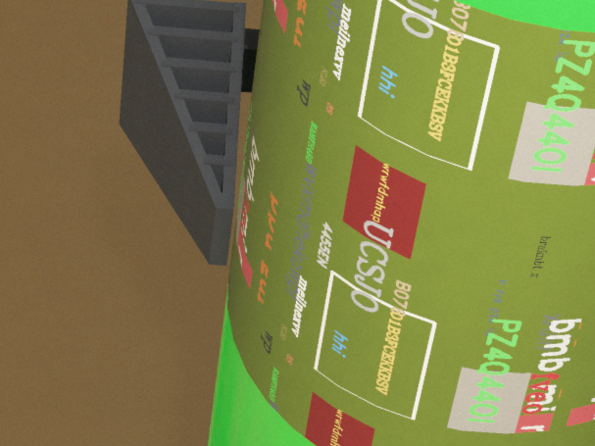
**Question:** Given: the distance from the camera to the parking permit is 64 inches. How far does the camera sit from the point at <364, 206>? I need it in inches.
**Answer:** Looks like 15.6 inches.

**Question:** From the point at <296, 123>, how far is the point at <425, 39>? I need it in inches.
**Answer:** About 1.6 inches, straight-line.

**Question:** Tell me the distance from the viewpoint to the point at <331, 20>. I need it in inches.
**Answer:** That's 14.9 inches.

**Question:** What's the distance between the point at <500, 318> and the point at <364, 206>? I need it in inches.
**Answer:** Just about 1.2 inches.

